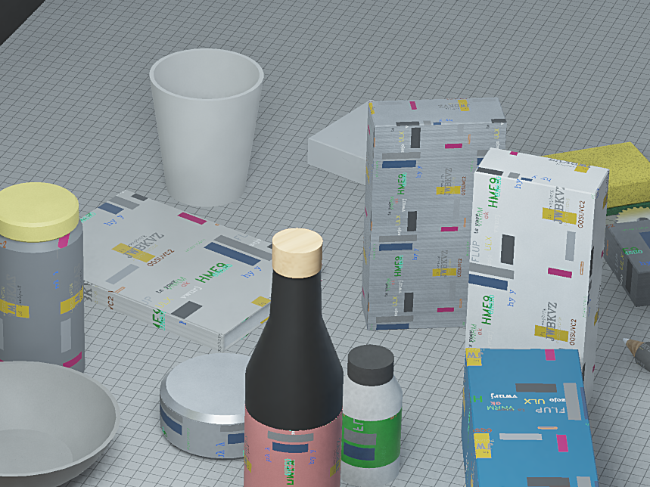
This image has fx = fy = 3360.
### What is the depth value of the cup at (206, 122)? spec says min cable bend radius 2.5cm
The range from the camera to the cup at (206, 122) is 245cm.

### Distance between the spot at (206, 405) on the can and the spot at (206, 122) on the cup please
A string stretched from the spot at (206, 405) on the can to the spot at (206, 122) on the cup would measure 32cm.

